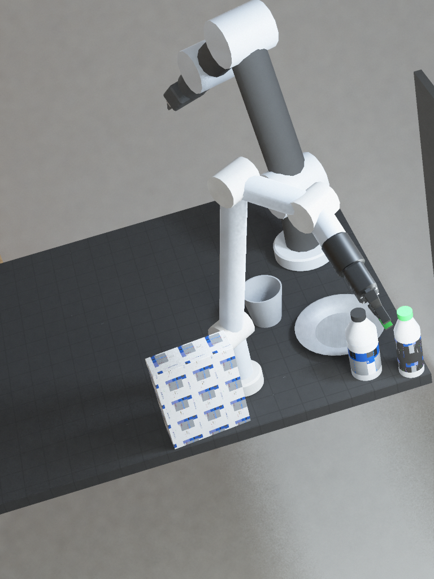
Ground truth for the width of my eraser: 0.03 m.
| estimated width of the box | 0.16 m |
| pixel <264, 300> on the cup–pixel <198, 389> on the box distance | 0.4 m |
